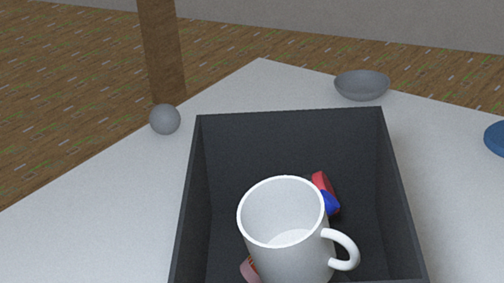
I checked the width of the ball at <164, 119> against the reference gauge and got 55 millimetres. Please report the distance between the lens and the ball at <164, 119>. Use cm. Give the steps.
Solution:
Actual size ≈ 5.5 cm (from the question)
Edge pixels: (150, 112), (178, 126)
Size in pixels = sqrt((178 - 150)^2 + (126 - 112)^2) = 31 px
Focal length ≈ 740 px
Depth = focal length * actual size / size in pixels = 740 * 5.5 / 31 = 131.3 cm
